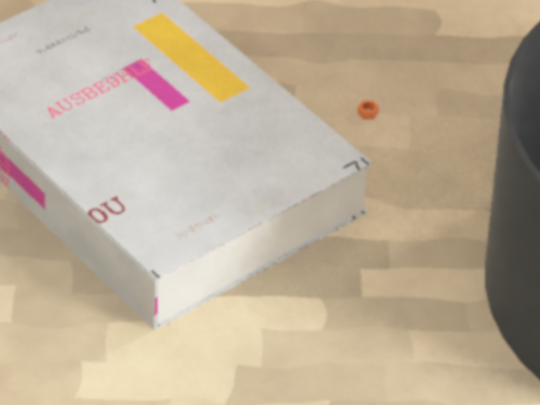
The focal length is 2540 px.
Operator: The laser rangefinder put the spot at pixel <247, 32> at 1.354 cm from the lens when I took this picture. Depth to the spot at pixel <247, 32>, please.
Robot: About 1.354 m, going by the photo. Is 1.354 cm a typo?
